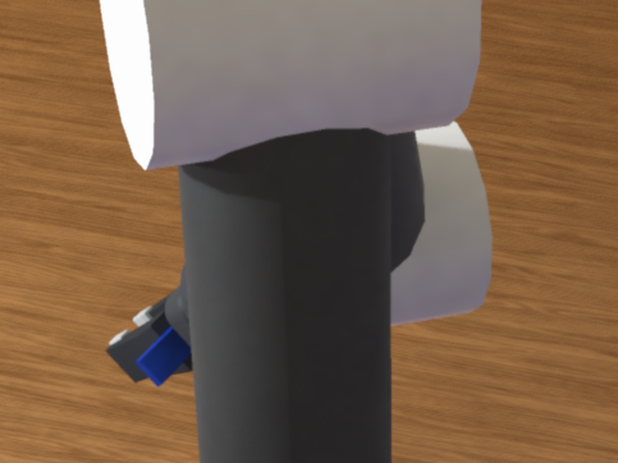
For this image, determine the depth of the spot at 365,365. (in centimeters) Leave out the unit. 44.6
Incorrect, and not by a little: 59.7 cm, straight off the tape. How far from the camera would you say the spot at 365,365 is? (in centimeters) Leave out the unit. 59.7
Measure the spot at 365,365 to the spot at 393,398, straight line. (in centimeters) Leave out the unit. 202.4
